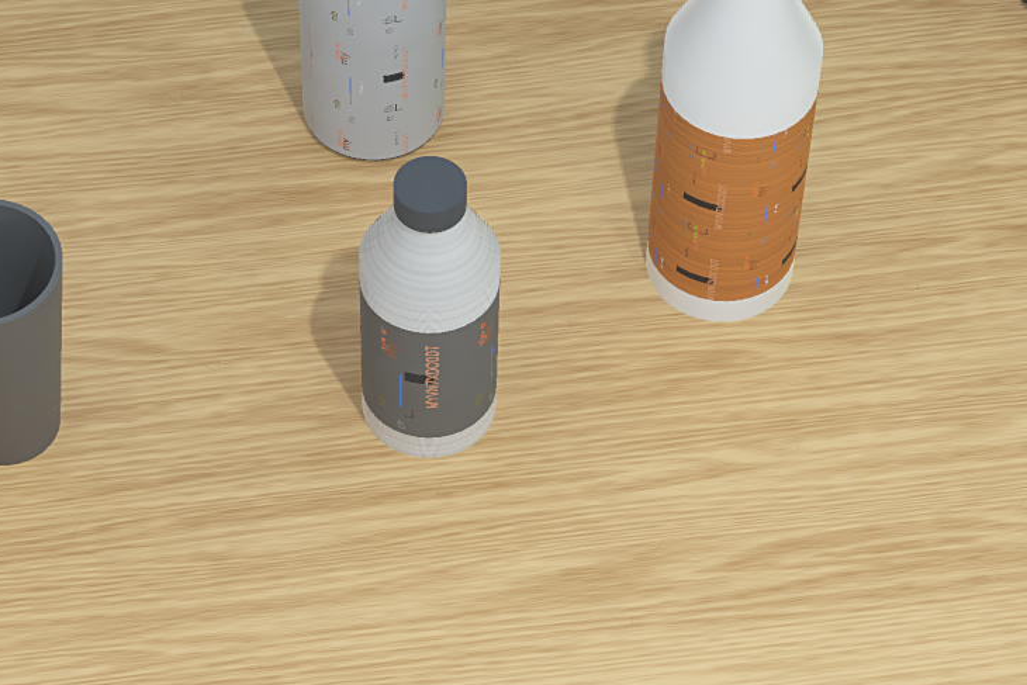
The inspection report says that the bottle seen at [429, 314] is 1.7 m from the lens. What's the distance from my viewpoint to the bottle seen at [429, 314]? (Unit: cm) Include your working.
Depth: about 170.0 cm (from the question)
So the depth is 170.0 cm.
